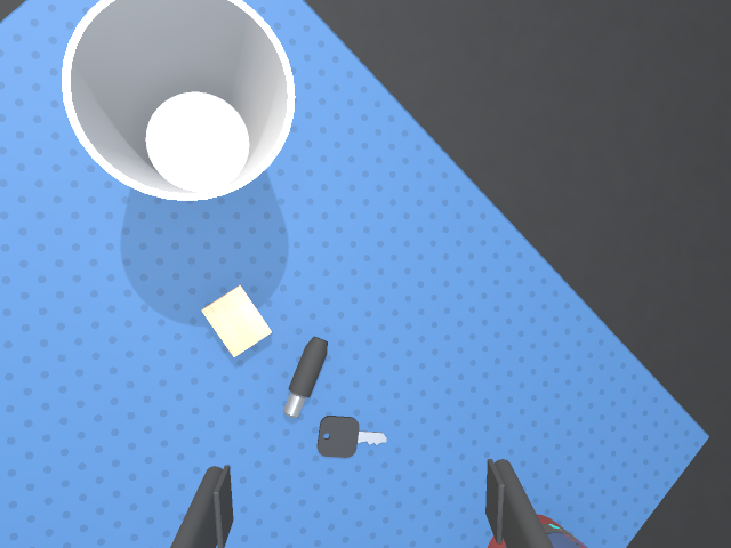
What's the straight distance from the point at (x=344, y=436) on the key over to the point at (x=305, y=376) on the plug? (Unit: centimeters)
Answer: I'd say 4.8 cm.
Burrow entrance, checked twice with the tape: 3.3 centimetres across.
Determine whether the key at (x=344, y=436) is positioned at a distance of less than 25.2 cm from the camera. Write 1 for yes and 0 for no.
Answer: 0
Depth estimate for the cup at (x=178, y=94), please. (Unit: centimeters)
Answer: 30.9 cm or so.
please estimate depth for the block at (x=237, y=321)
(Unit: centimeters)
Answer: Close to 30.8 cm.
